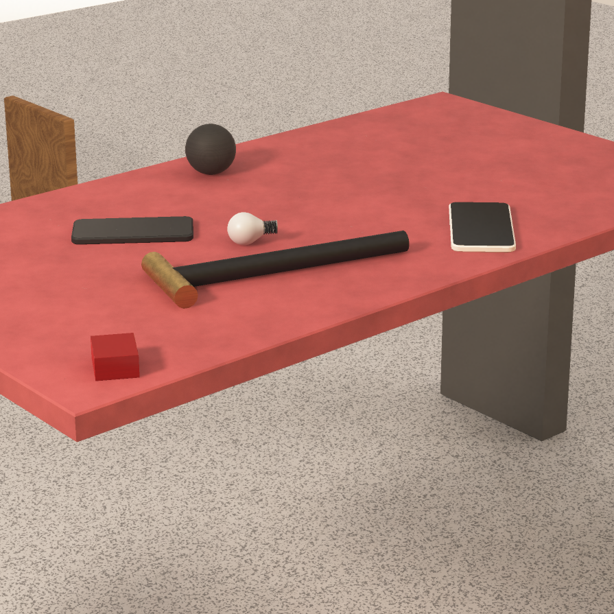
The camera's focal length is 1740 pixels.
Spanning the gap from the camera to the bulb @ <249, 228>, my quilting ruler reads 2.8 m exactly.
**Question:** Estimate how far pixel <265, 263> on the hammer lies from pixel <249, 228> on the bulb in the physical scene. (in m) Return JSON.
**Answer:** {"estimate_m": 0.13}

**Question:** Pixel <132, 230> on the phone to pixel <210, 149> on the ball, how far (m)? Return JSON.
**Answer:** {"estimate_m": 0.31}

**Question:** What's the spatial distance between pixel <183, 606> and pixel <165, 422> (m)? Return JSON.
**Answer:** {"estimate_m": 0.98}

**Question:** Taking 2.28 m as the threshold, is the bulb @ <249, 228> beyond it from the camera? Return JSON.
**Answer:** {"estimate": true}

